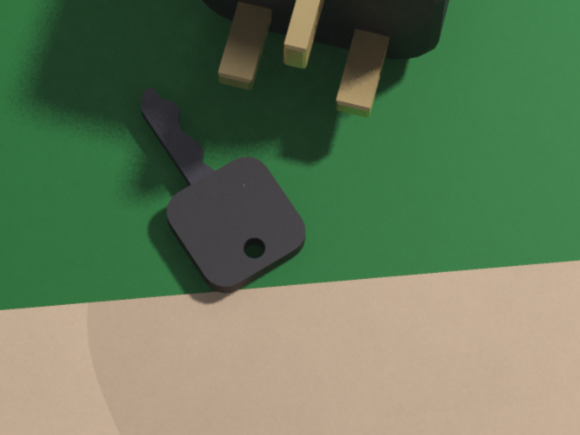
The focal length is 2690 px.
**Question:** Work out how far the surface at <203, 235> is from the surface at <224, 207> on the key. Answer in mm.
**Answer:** ~7 mm

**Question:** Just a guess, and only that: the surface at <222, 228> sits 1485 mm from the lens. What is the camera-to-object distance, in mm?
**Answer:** ~485 mm

